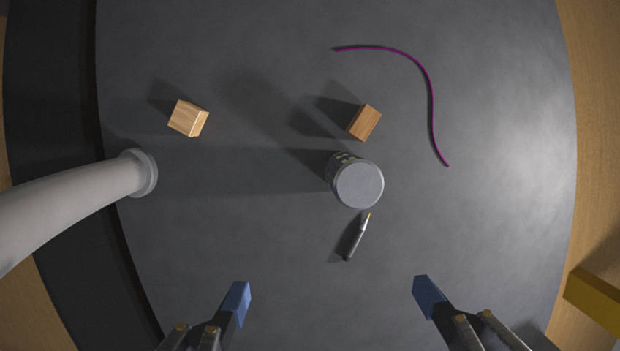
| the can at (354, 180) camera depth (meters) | 0.342 |
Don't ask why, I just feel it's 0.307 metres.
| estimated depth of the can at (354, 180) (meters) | 0.342 |
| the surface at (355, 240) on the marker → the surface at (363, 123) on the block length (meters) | 0.199 |
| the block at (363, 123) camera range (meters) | 0.414 |
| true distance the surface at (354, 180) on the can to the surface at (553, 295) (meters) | 0.781 |
